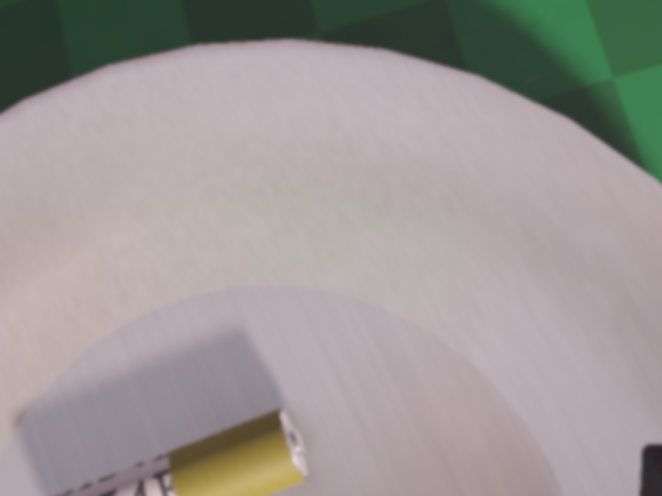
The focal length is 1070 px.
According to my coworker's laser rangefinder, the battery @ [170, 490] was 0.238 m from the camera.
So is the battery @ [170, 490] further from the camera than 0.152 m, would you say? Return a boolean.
true

